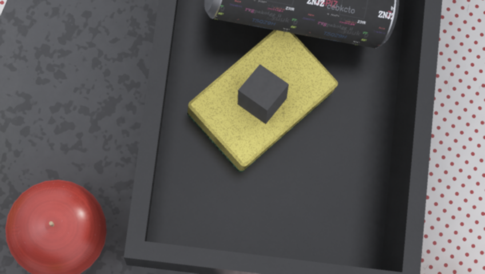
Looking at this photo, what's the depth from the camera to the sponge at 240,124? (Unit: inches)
Roughly 31 inches

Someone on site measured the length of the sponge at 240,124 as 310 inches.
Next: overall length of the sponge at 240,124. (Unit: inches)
310 inches can't be right. It looks like about 4 inches.

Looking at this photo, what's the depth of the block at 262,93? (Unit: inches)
Roughly 30 inches

